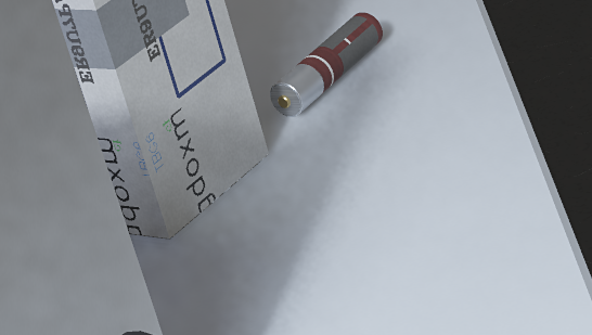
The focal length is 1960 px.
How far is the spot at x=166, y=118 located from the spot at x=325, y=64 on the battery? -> about 7.1cm
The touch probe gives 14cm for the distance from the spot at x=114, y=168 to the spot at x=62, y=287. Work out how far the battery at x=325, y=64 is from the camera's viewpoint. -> about 53cm
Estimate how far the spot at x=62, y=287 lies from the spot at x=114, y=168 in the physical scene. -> 14cm
